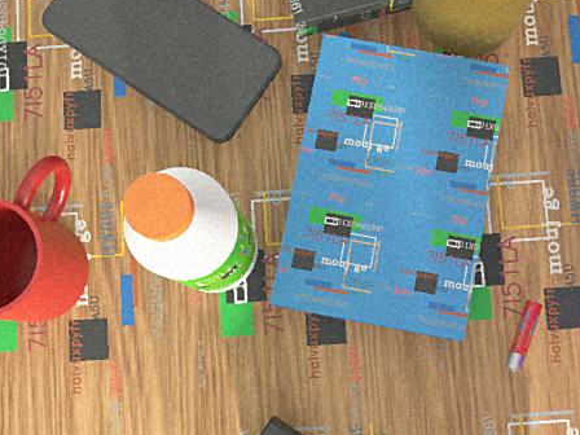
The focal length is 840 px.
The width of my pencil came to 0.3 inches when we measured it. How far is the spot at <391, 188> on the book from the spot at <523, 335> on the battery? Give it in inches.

4.8

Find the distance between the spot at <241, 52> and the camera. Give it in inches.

21.8

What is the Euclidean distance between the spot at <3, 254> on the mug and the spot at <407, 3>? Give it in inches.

12.1

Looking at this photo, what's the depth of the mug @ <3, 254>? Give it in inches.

21.6

